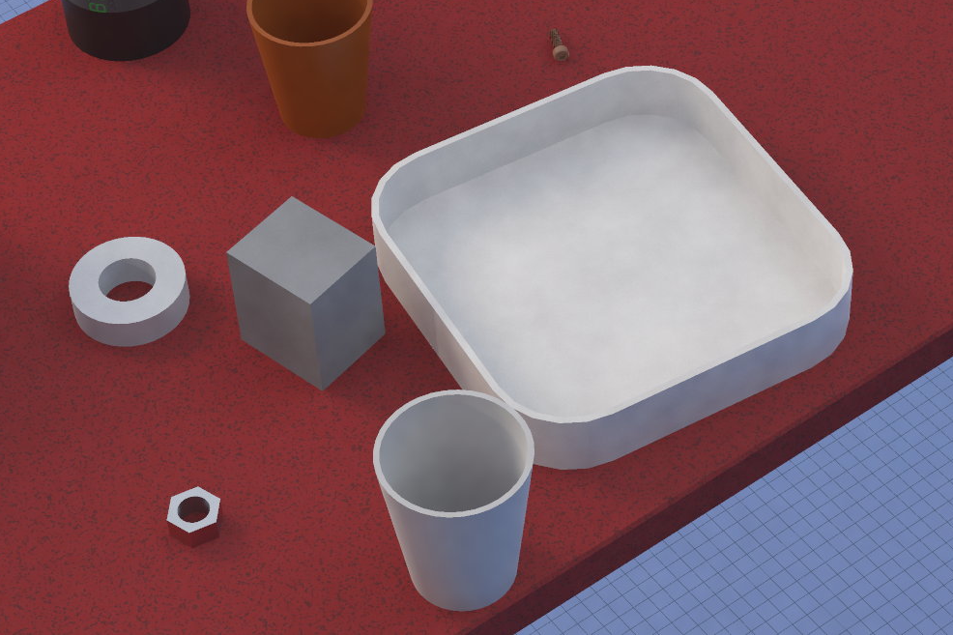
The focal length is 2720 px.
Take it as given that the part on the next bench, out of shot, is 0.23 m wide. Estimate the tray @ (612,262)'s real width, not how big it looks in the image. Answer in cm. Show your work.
Distance ≈ 148.5 cm
Endpoints: (431, 345), (788, 178)
Apparent size = √((788 - 431)² + (345 - 178)²) = 394 px
Actual size = distance · apparent size / focal length = 148.5 · 394 / 2720 = 21.5 cm
